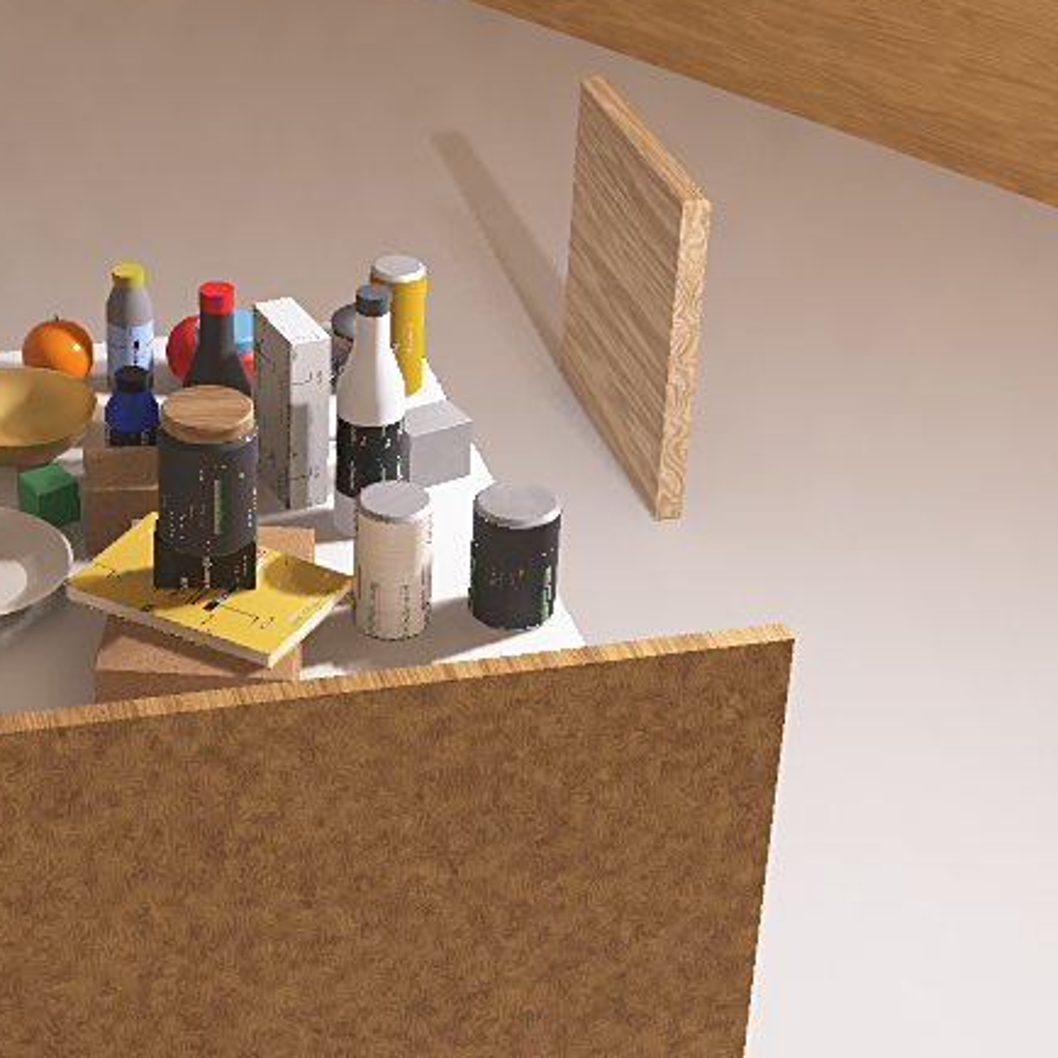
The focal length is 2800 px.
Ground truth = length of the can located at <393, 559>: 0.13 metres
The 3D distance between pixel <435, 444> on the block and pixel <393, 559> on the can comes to 0.26 metres.
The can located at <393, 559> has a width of 0.06 metres.
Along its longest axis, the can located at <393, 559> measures 0.13 metres.
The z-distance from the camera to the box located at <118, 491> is 2.37 metres.
